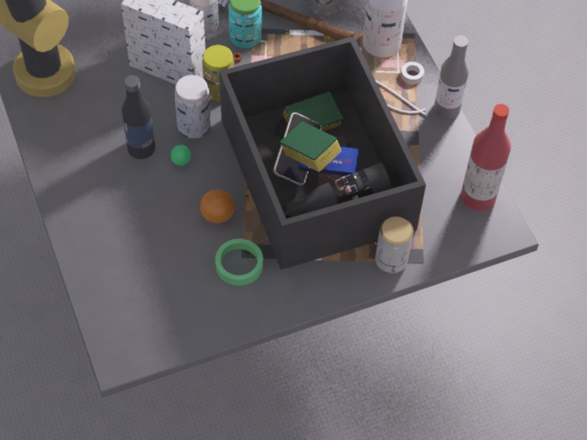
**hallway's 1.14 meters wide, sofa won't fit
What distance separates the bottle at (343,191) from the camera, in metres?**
2.53

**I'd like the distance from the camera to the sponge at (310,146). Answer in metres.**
2.53

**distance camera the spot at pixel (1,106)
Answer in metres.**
3.65

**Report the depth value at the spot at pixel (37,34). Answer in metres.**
2.6

